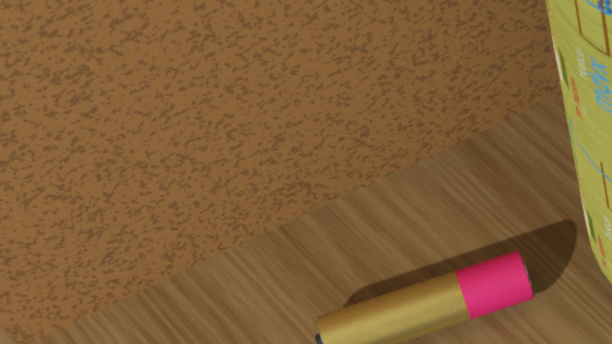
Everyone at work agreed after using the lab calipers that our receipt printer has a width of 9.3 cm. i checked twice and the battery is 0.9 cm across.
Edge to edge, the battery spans 0.9 cm.
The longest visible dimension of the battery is 3.9 cm.
